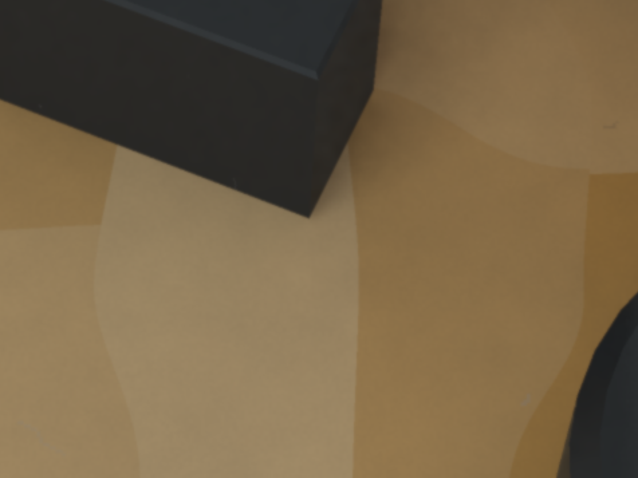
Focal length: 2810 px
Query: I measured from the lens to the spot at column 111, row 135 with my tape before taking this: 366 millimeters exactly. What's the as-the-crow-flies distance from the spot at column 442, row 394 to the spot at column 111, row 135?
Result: 56 millimeters
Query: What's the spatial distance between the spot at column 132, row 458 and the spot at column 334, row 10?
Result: 60 millimeters
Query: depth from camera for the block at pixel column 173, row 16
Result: 338 millimeters
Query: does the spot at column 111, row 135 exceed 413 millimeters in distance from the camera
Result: no
